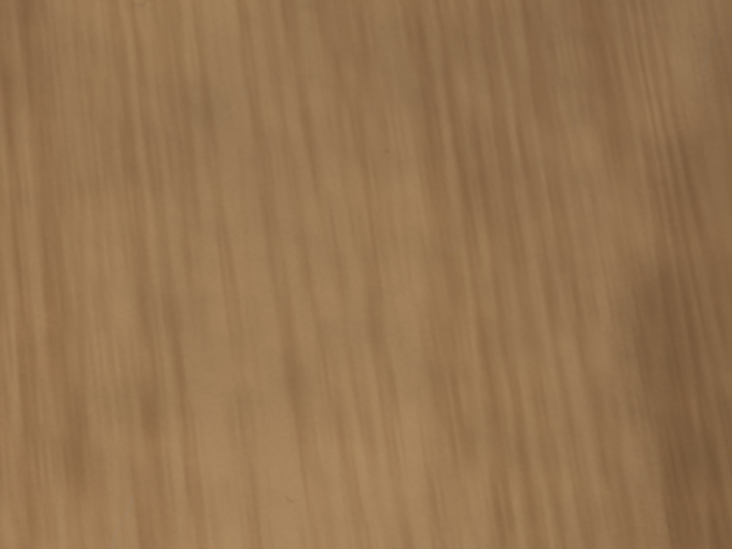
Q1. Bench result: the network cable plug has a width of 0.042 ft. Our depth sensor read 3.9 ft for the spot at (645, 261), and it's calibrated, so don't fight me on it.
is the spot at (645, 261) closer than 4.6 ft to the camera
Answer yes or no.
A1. yes

